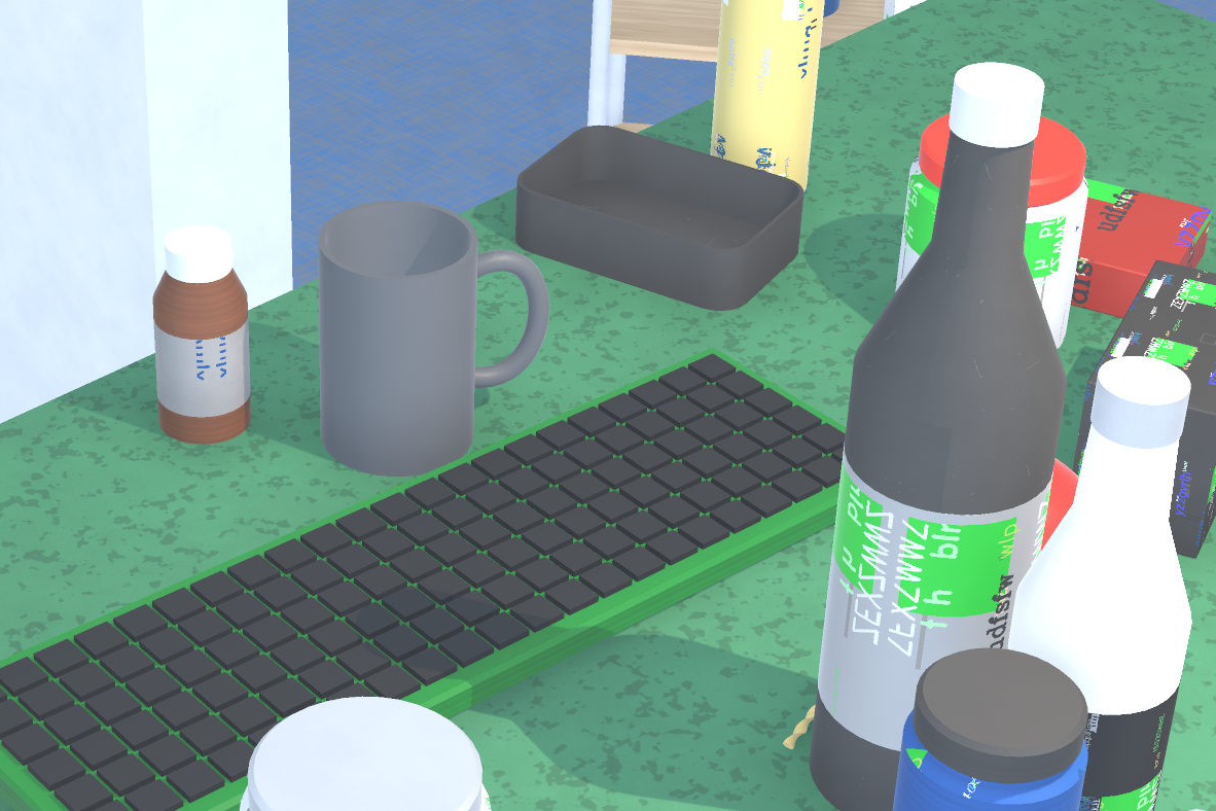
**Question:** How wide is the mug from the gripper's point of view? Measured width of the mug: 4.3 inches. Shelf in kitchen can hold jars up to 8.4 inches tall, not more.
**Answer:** 4.3 inches

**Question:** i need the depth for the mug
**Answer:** approx. 48.2 inches

